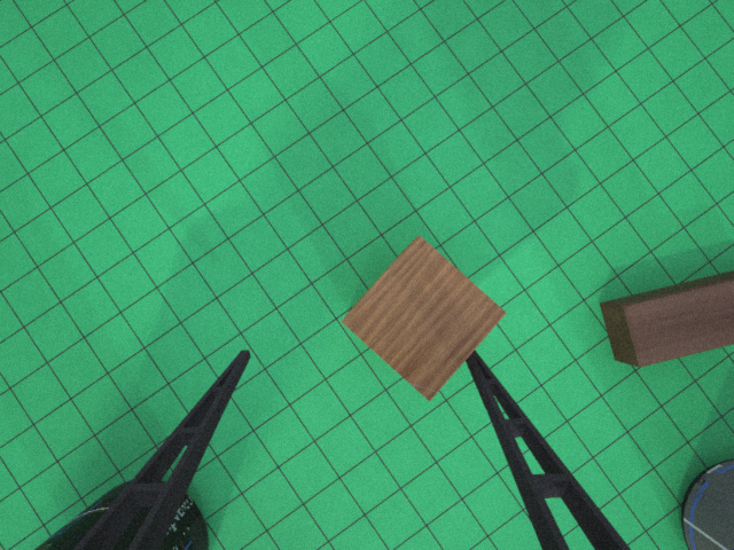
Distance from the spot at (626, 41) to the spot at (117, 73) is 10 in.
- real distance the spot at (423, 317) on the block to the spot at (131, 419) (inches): 5.7
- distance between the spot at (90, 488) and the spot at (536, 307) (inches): 8.9
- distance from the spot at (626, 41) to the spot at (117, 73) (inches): 10
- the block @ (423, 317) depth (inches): 4
